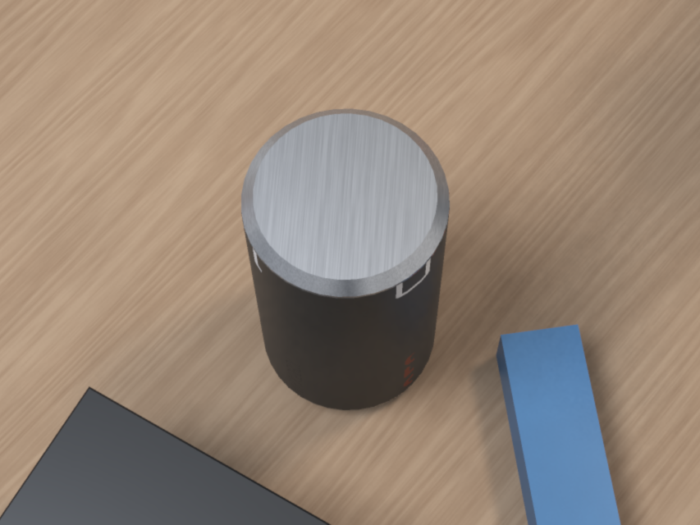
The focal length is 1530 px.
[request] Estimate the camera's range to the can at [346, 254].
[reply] Approximately 47.2 cm
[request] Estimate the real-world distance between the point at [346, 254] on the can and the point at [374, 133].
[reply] Approximately 4.3 cm
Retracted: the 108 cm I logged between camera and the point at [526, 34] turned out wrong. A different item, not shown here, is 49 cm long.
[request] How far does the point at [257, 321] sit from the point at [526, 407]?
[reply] Approximately 11.1 cm
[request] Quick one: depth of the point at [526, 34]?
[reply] Approximately 64.4 cm
